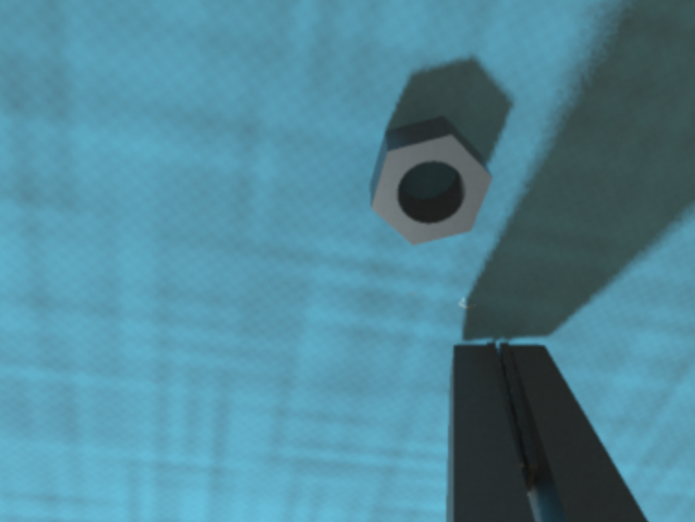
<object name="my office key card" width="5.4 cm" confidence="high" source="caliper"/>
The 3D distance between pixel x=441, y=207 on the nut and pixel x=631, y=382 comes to 6.2 cm.
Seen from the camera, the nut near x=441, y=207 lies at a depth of 9.5 cm.
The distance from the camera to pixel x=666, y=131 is 9.2 cm.
